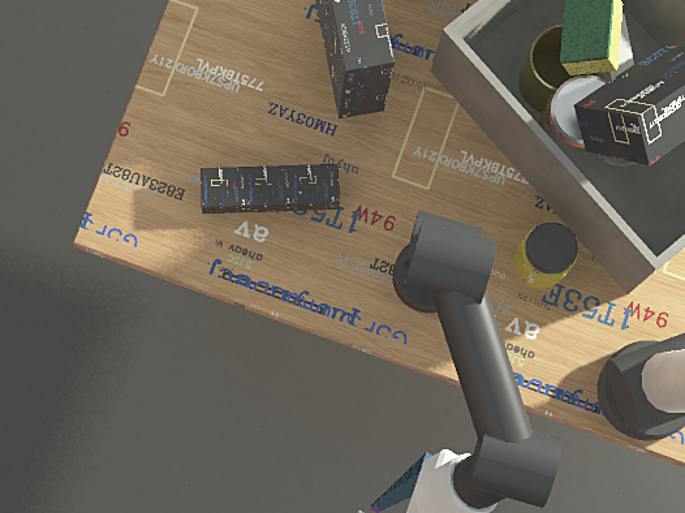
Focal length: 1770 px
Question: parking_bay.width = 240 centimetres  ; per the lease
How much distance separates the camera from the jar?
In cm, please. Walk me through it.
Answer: True span ≈ 6.5 cm
Edge pixels: (524, 238), (567, 271)
Span in the image = √((567 - 524)² + (271 - 238)²) = 54 px
Distance = focal length · true span / span in the image = 1770 · 6.5 / 54 = 213.1 cm
